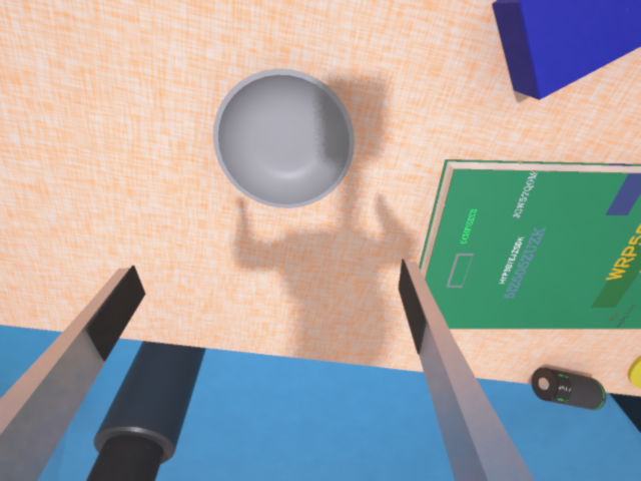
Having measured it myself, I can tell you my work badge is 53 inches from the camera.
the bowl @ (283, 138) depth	8.7 inches
